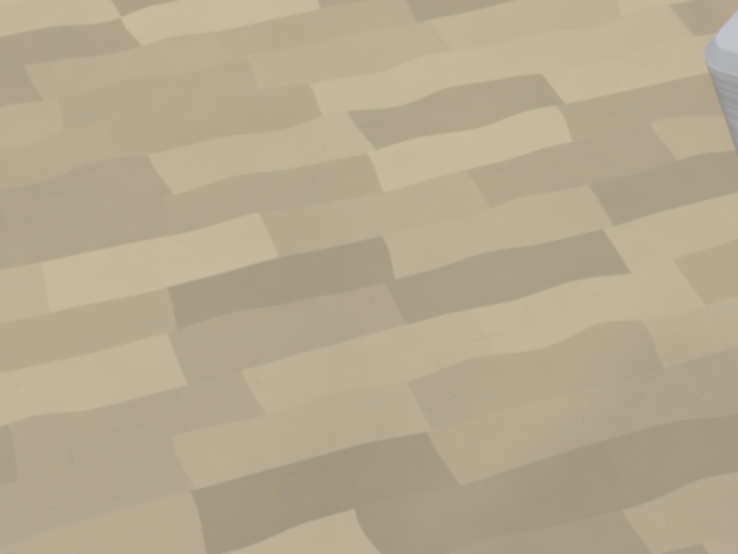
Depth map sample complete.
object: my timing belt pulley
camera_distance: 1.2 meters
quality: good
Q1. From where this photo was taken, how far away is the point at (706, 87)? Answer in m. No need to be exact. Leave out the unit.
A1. 0.94

